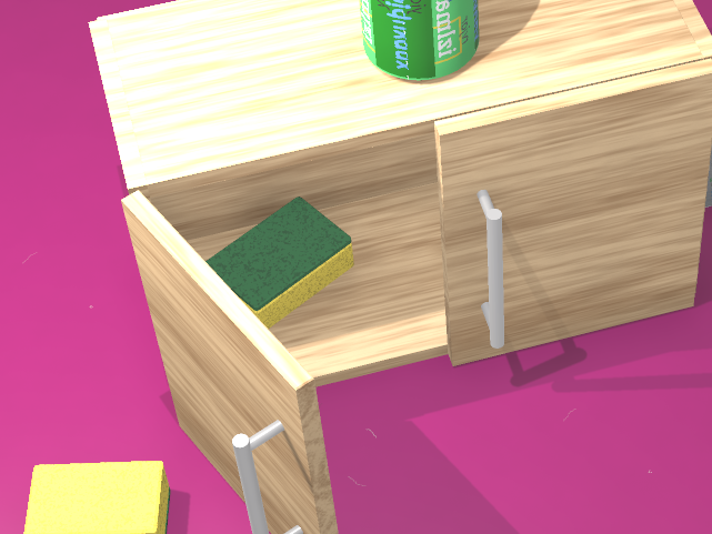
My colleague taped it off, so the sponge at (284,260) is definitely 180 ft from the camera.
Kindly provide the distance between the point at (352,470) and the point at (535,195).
0.8 ft
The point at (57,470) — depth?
4.6 ft
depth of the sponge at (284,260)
180 ft can't be right. It looks like about 4.9 ft.
